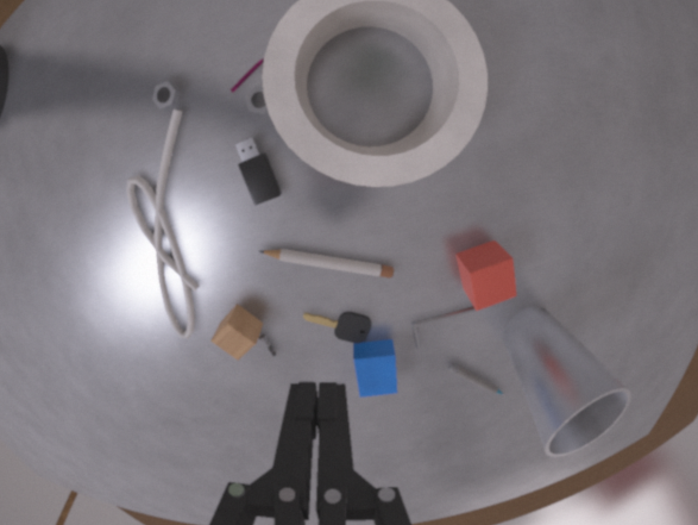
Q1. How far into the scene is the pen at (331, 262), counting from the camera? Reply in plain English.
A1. The depth of the pen at (331, 262) is 0.212 m.

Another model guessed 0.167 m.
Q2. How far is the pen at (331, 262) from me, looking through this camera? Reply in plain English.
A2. The distance from the camera to the pen at (331, 262) is 0.212 m.

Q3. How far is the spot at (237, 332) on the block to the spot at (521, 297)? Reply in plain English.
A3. Straight-line distance, the spot at (237, 332) on the block to the spot at (521, 297): 0.222 m.

